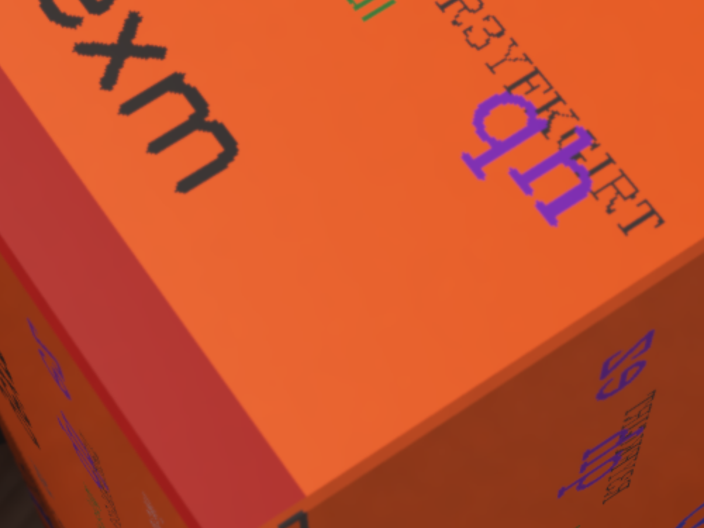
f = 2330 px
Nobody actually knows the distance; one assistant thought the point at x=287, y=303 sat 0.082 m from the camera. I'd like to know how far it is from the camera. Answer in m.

0.187 m

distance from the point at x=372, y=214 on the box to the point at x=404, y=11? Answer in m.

0.019 m

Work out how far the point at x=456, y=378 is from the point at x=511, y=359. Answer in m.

0.005 m

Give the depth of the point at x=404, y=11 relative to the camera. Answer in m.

0.198 m

